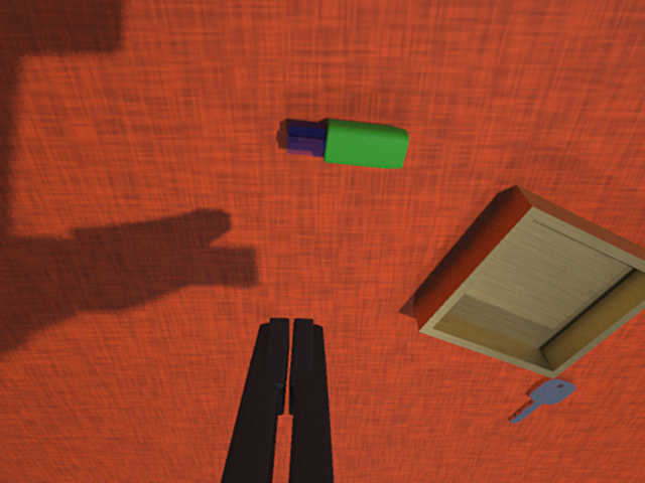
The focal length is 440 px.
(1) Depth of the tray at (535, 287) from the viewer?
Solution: The tray at (535, 287) sits 23cm from the camera.
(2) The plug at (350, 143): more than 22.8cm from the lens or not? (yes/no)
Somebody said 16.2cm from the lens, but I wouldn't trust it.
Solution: No.
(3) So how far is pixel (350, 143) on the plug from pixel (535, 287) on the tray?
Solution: Measured in 3D, the distance from pixel (350, 143) on the plug to pixel (535, 287) on the tray is 13.1cm.
